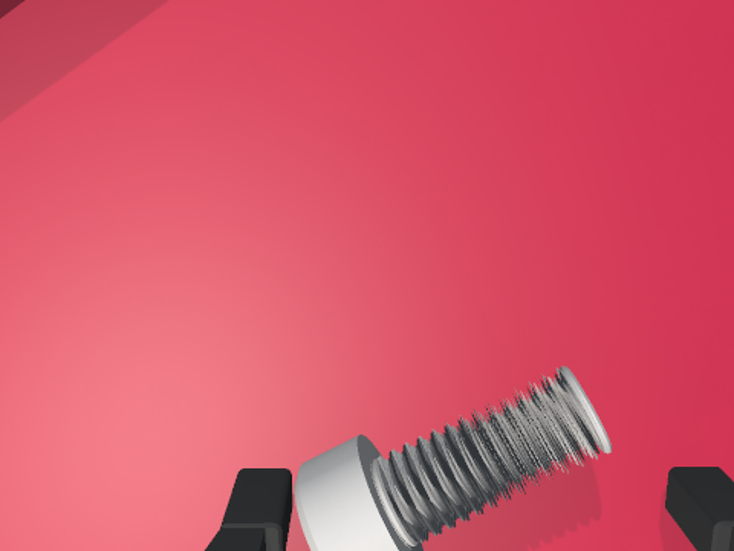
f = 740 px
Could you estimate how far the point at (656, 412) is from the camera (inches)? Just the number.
5.3
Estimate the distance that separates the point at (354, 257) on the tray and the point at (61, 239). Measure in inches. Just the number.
1.9
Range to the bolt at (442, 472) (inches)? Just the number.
4.6
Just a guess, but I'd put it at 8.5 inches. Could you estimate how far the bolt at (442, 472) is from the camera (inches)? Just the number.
4.6
